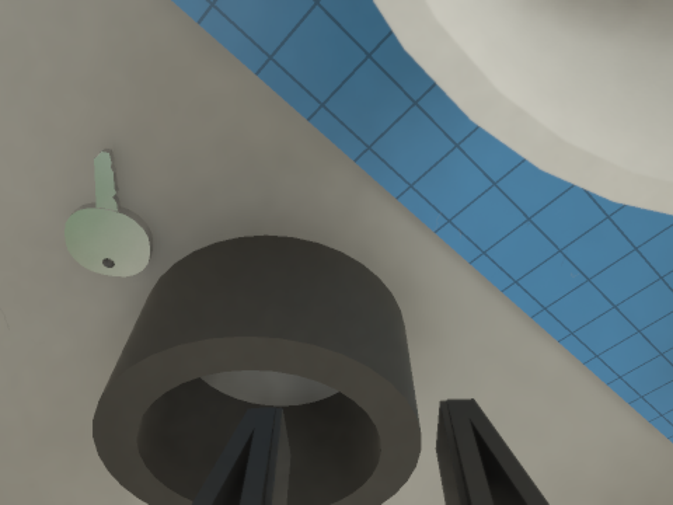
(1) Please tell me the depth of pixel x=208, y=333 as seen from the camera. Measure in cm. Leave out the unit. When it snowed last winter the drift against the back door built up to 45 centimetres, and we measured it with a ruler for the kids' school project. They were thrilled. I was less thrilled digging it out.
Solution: 13.7
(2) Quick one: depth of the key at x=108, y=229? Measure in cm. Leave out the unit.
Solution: 16.9
